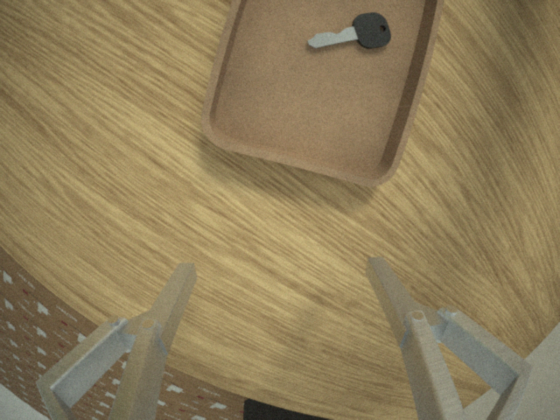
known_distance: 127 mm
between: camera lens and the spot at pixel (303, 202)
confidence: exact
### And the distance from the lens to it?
Along the camera's viewing axis, the spot at pixel (303, 202) is 127 mm out.

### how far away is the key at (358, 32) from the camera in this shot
The z-distance from the camera to the key at (358, 32) is 93 mm.

